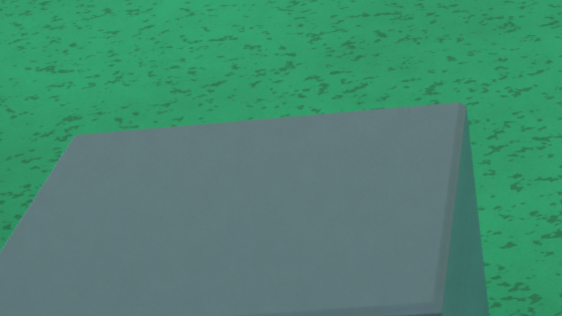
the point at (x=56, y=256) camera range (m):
0.224
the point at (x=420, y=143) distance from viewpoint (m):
0.242
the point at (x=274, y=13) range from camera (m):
0.472
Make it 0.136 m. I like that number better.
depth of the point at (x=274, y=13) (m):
0.472
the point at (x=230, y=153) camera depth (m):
0.248
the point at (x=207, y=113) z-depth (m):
0.408
